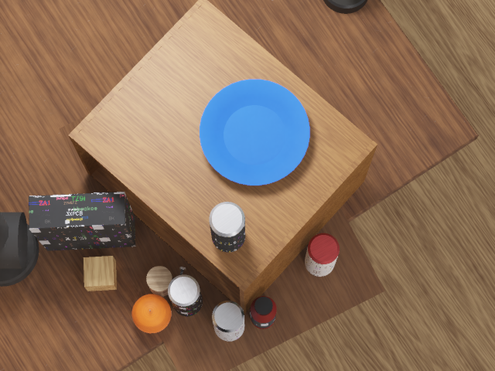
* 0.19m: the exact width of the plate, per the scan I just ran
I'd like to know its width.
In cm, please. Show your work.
Real span ≈ 19.0 cm (as stated)
Answer: 19.0 cm
